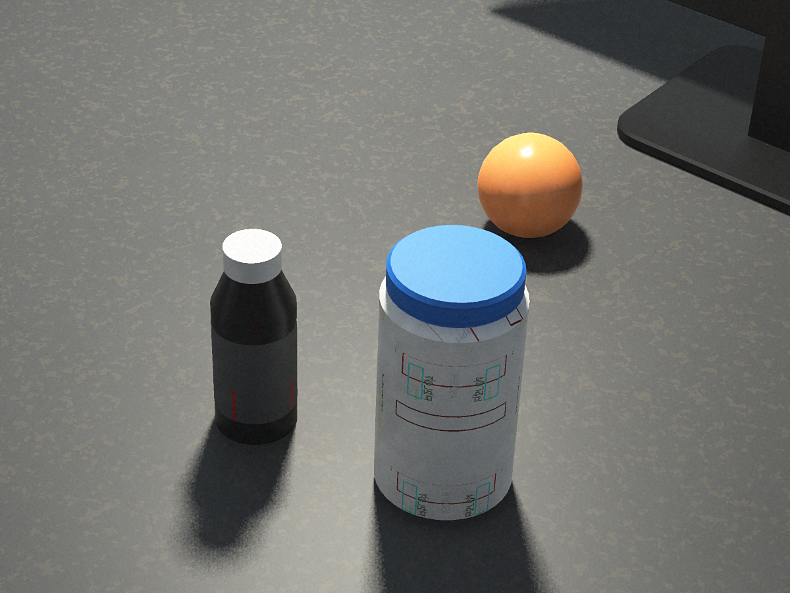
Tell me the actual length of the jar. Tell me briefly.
Probably 6 in.
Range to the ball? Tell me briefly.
Approximately 40.5 in.
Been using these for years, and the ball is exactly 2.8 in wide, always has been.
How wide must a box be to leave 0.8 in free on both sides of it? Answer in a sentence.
That comes to 4.4 in.
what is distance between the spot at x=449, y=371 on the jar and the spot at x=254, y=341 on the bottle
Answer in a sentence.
It comes to 5.1 in.
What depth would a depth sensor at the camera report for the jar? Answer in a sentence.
The depth is 34.6 in.
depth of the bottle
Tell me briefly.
37.5 in from the camera.
